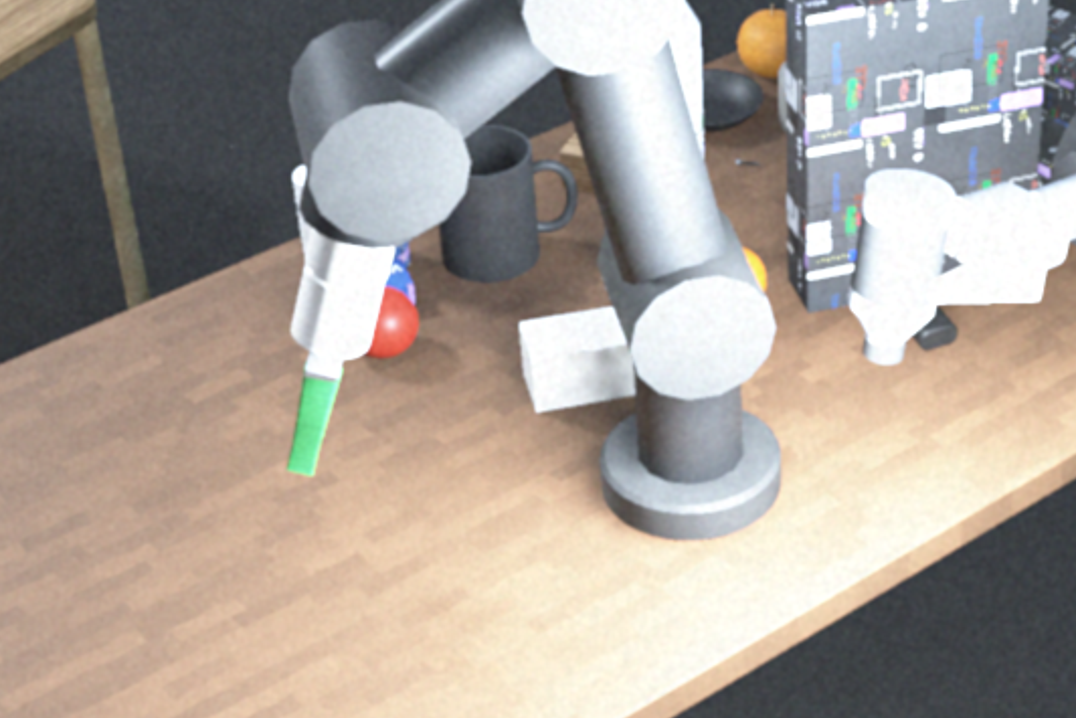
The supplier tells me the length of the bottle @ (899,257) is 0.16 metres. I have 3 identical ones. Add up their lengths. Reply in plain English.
That comes to 0.48 metres.

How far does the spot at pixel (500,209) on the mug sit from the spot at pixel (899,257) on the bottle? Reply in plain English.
It comes to 0.57 metres.

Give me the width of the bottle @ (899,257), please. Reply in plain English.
0.07 metres

